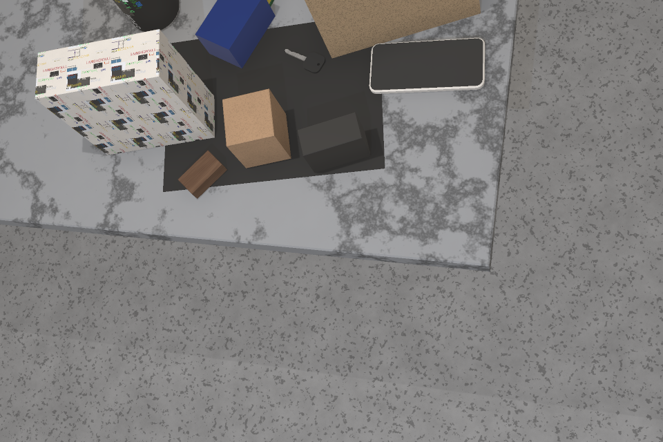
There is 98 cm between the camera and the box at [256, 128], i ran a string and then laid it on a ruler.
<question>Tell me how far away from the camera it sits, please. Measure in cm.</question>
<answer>98 centimeters.</answer>
